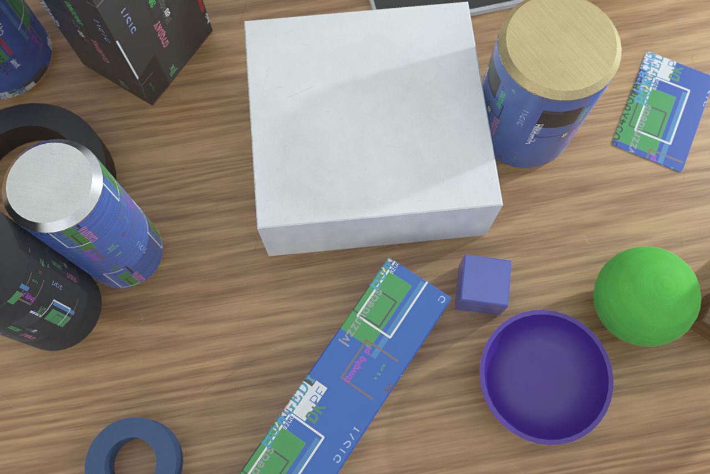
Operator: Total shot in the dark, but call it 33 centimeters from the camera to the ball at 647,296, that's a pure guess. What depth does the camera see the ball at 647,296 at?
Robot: 43.1 centimeters.
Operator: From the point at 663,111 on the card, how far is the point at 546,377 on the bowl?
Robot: 22.1 centimeters.
